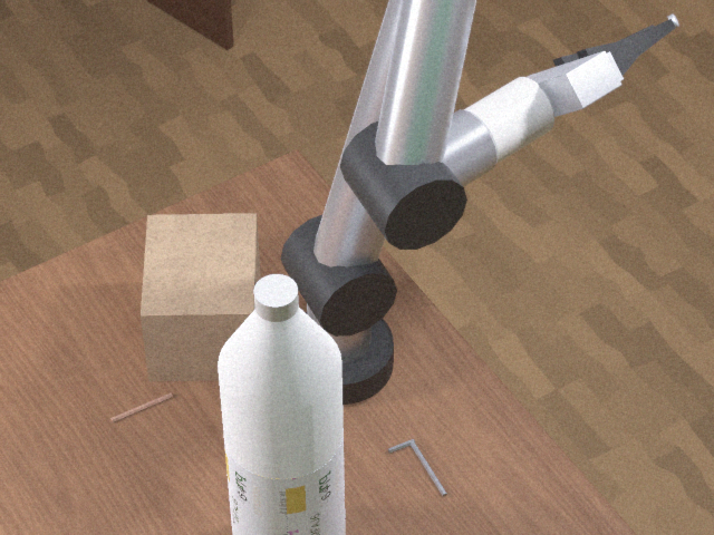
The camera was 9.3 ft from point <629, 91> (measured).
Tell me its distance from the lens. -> 9.3 ft.
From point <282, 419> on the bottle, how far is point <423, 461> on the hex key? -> About 0.8 ft.
